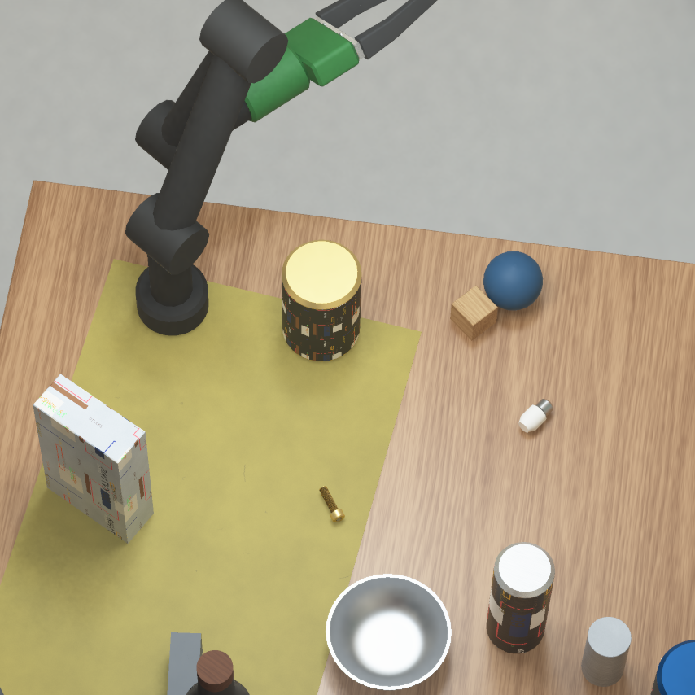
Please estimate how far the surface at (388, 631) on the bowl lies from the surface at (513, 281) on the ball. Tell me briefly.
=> Roughly 0.36 m.
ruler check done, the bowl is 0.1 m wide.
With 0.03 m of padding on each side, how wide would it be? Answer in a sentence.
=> Going by the figure you gave, it's 0.16 m.
